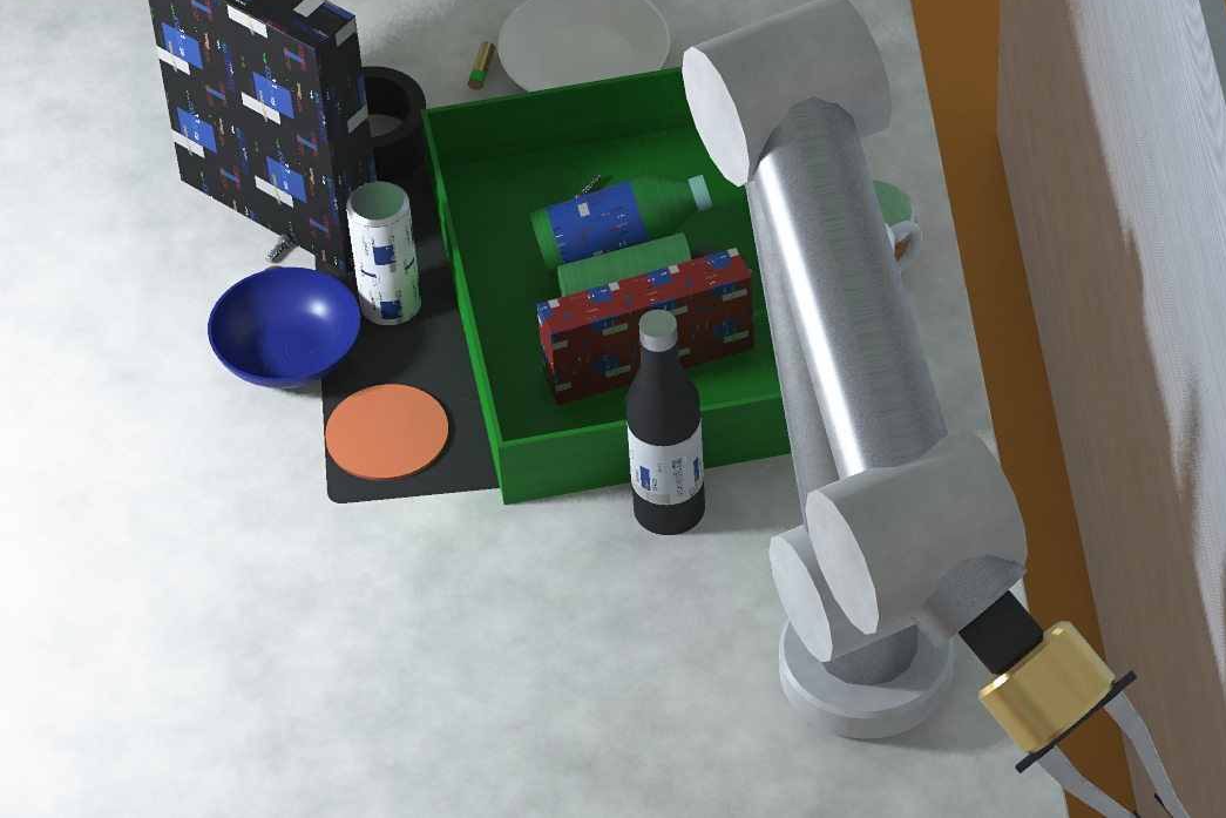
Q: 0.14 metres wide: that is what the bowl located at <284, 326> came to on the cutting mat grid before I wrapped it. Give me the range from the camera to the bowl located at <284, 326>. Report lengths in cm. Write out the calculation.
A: Physical size = 14.0 cm (as stated)
Endpoints: (208, 327), (358, 327)
Size in the image = 358 - 208 = 150 px
Focal length ~ 4290 px
Depth = focal length * physical size / size in the image = 4290 * 14.0 / 150 = 400.4 cm
